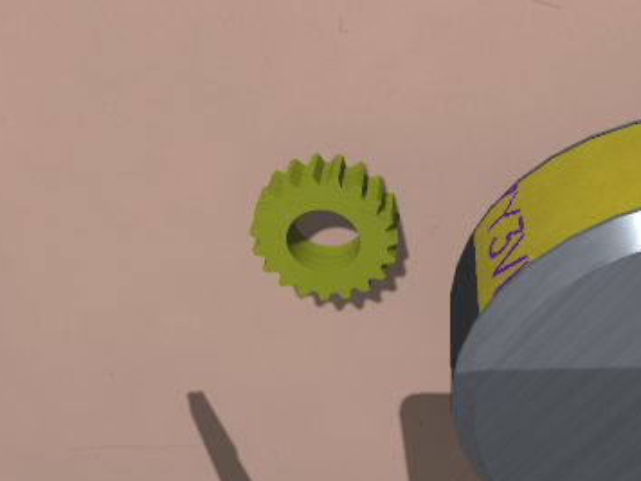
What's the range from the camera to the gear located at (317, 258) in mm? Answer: 161
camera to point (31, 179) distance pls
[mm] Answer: 164
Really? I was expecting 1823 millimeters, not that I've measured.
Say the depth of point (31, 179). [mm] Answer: 164
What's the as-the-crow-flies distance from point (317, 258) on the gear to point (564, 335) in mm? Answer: 54
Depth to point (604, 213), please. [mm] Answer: 121
